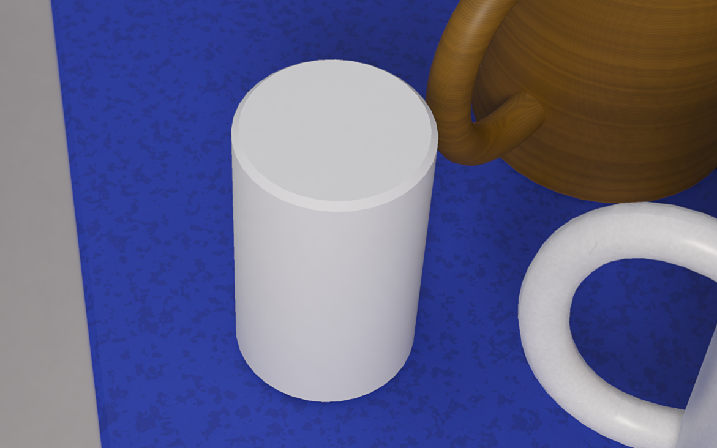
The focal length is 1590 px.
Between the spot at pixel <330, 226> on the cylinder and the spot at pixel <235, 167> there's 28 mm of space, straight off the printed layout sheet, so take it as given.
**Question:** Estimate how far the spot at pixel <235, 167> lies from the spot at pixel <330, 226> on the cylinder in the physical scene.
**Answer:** 28 mm.

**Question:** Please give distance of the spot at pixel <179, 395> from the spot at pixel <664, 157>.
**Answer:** 153 mm.

